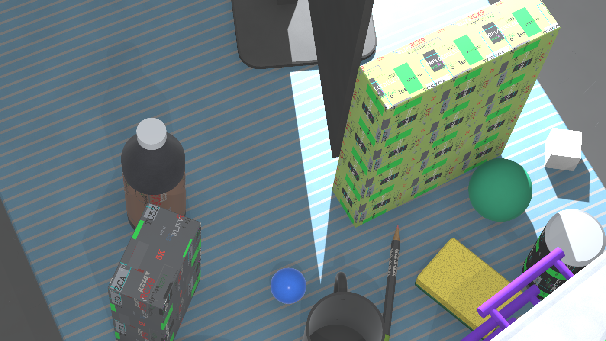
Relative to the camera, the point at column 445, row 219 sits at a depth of 1.6 m.
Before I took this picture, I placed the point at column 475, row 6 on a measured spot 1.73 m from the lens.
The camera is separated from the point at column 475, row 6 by 1.73 m.
